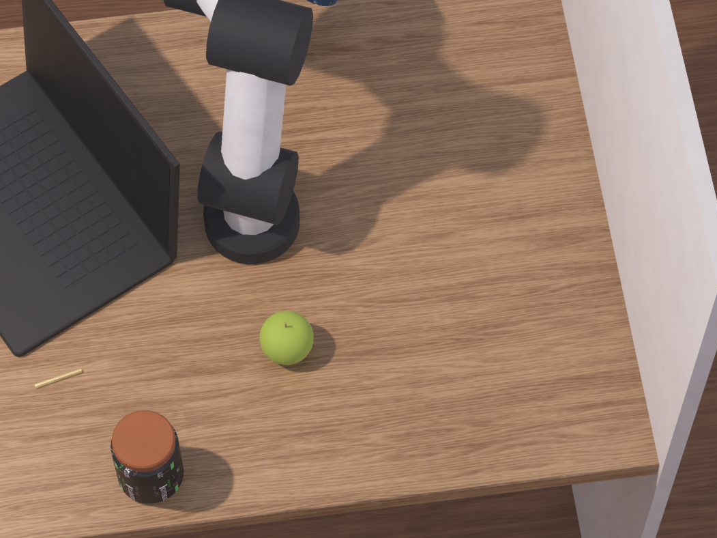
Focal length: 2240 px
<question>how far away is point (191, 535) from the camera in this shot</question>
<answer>11.4 feet.</answer>
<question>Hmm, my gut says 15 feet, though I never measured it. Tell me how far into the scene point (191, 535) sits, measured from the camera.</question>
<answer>Estimated at 11.4 feet.</answer>
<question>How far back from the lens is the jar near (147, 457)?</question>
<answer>Its depth is about 8.6 feet.</answer>
